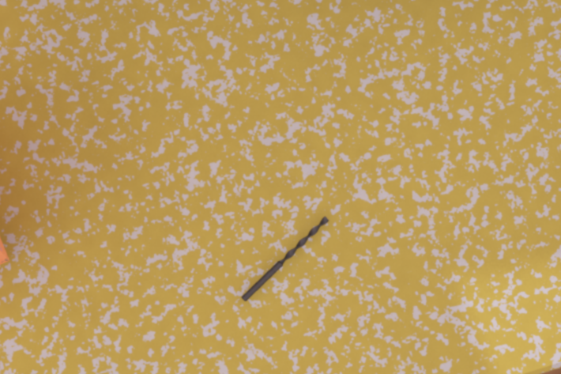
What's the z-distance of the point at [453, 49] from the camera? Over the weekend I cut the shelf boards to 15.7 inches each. 44.2 inches
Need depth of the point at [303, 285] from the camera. 43.6 inches
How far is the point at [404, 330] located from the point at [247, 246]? 3.2 inches
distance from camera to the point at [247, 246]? 43.7 inches
